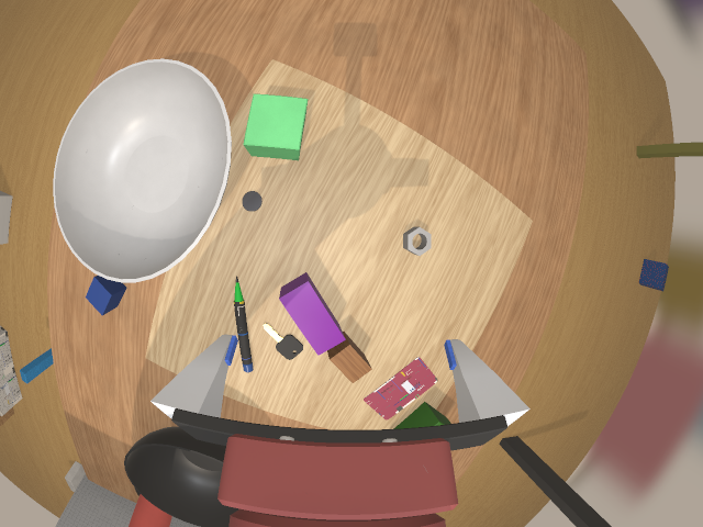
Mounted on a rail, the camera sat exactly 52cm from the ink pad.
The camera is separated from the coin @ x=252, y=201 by 25cm.
